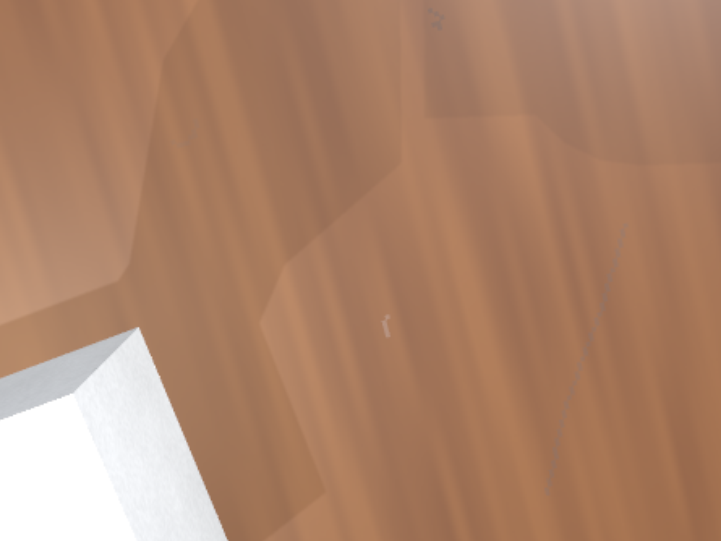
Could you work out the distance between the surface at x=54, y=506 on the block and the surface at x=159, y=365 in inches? 1.4
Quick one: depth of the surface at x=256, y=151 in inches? 5.3
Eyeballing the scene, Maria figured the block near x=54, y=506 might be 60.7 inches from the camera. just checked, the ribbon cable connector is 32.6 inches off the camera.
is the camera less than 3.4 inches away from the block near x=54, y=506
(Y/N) N
